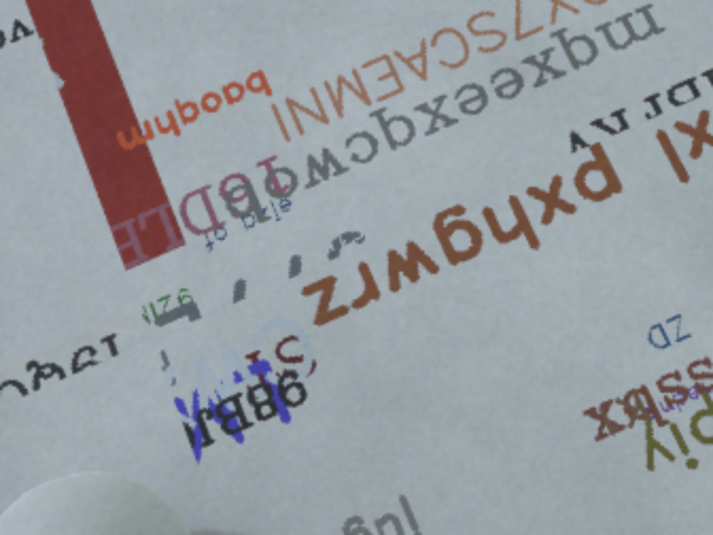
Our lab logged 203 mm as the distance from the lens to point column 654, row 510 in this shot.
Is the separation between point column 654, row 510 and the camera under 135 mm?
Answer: No.
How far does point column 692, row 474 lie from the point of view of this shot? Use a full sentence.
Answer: Point column 692, row 474 has a depth from the camera of 204 mm.
